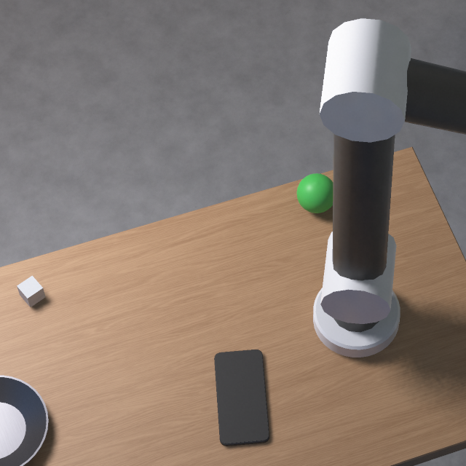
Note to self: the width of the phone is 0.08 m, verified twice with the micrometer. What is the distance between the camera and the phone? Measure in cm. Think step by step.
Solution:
Physical size = 8.0 cm (from the question)
Edges: (217, 399), (266, 395)
Size in the image = sqrt((266 - 217)^2 + (399 - 395)^2) = 49 px
Focal length ≈ 1530 px
Distance = focal length * physical size / size in the image = 1530 * 8.0 / 49 = 249.8 cm
